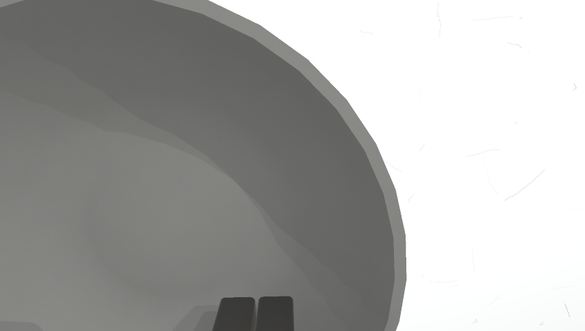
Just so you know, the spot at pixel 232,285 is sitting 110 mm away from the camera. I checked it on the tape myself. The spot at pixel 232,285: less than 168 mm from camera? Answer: yes
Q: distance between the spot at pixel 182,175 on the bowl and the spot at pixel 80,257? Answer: 39 mm
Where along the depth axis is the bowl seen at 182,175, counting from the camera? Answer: 101 mm
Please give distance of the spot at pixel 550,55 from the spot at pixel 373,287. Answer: 77 mm
